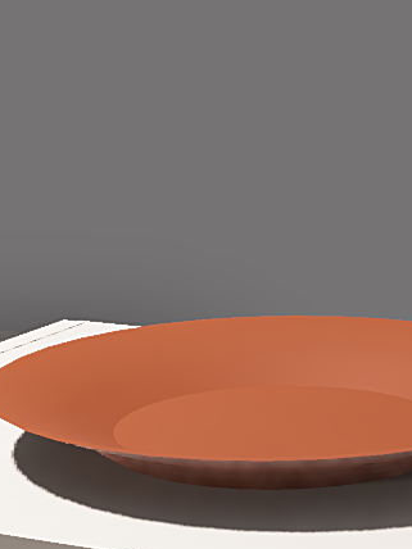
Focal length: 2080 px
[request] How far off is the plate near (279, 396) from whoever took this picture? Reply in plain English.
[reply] That's 28 inches.
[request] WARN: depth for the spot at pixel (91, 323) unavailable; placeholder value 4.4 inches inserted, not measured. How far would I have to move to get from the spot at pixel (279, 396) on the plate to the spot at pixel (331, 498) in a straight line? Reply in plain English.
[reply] Just about 4.2 inches.
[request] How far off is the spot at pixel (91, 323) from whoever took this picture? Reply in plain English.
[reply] It's 33.5 inches away.
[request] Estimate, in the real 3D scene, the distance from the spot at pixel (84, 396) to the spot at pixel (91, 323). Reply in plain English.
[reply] The distance is about 6.3 inches.
